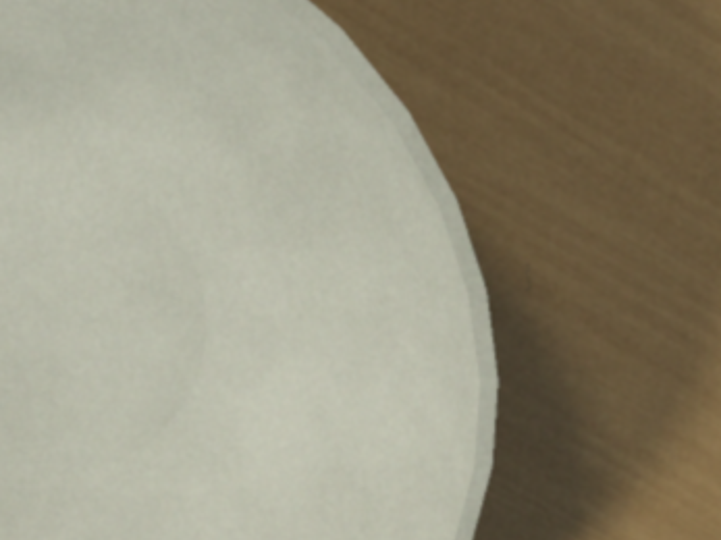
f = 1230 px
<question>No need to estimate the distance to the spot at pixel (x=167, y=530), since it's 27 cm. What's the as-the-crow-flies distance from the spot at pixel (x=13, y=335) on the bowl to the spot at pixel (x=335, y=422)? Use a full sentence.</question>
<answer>Going straight from the spot at pixel (x=13, y=335) on the bowl to the spot at pixel (x=335, y=422) covers 7.2 cm.</answer>
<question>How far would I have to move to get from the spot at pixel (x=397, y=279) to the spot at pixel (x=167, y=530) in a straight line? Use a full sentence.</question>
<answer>A string stretched from the spot at pixel (x=397, y=279) to the spot at pixel (x=167, y=530) would measure 8.5 cm.</answer>
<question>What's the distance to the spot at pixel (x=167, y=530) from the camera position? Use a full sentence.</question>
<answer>Relative to the camera, the spot at pixel (x=167, y=530) sits at a depth of 27 cm.</answer>
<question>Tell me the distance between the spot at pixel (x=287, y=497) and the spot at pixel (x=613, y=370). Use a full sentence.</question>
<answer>A string stretched from the spot at pixel (x=287, y=497) to the spot at pixel (x=613, y=370) would measure 7.4 cm.</answer>
